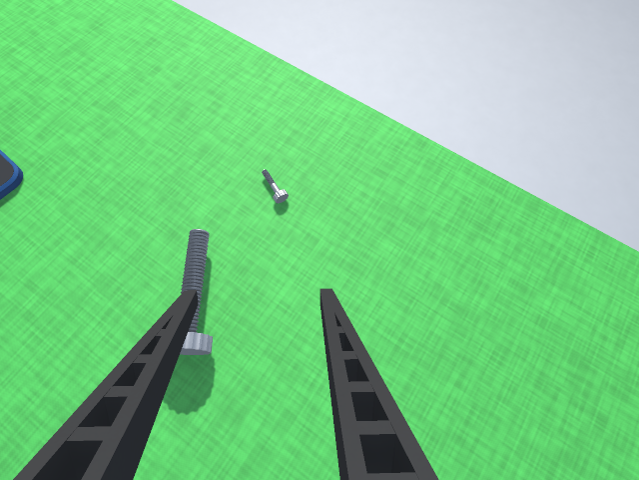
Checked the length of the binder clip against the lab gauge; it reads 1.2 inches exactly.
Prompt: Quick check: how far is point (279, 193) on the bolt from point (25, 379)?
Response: 6.9 inches.

